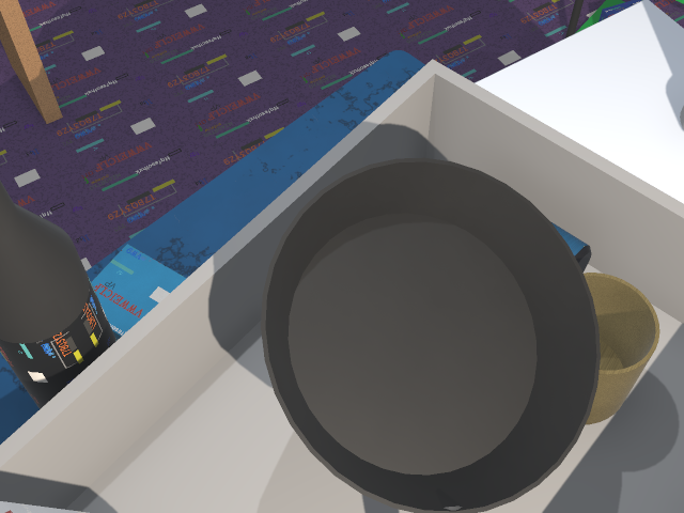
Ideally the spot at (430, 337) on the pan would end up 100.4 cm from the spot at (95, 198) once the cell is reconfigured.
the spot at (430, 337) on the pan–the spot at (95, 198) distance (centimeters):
138.5
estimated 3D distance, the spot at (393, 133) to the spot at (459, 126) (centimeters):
6.5
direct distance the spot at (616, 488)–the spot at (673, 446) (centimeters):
6.1
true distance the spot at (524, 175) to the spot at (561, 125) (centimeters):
14.5
